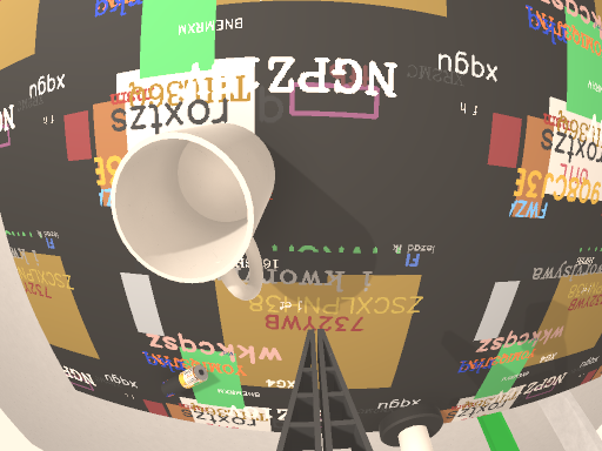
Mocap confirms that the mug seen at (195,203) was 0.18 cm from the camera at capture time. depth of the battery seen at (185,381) 29.4 cm
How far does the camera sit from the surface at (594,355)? 31.5 cm
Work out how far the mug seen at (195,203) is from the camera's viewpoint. I think there's been a mix-up: it looks like 23.5 cm, not 0.18 cm.
